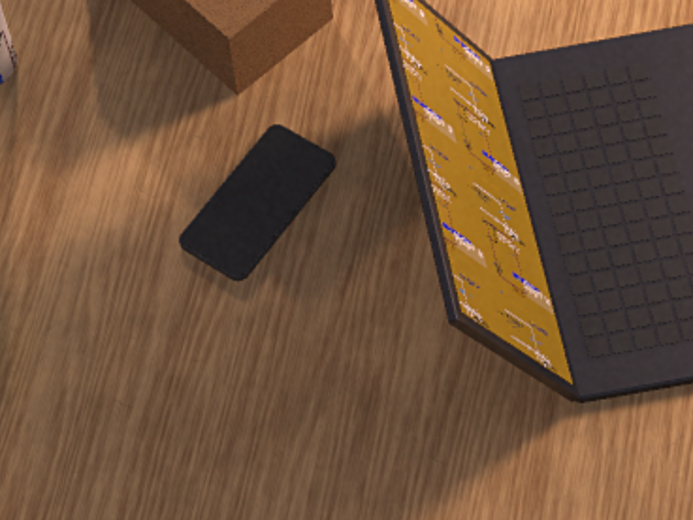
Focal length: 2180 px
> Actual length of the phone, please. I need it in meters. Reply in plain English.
The longest visible dimension of the phone is 0.14 m.
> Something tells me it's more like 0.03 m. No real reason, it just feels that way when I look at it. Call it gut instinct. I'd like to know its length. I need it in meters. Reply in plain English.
The overall length of the phone works out to 0.14 m.
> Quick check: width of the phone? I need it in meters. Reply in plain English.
The phone measures 0.07 m across.
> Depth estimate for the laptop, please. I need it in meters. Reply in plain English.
Along the camera's viewing axis, the laptop is 1.8 m out.
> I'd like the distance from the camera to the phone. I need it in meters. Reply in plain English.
The phone is at a depth of 1.84 m.
